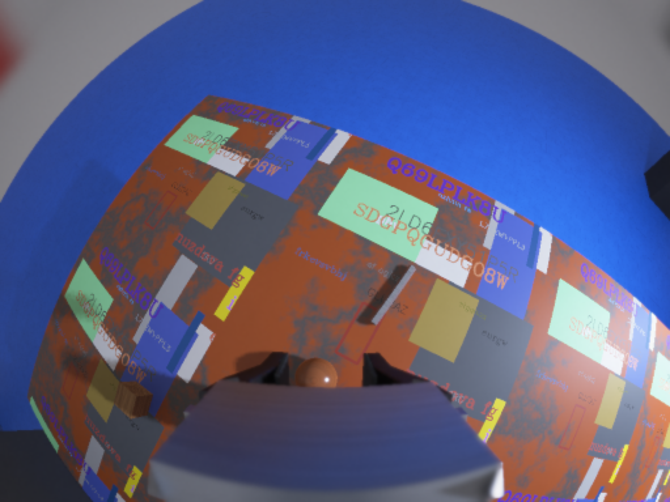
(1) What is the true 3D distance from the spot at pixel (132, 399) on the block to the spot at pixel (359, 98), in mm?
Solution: About 1609 millimetres
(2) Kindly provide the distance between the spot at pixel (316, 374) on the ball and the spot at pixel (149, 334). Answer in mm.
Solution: About 221 millimetres
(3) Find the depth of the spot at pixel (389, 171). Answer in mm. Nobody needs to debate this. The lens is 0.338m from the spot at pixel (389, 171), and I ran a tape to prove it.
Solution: 338 millimetres
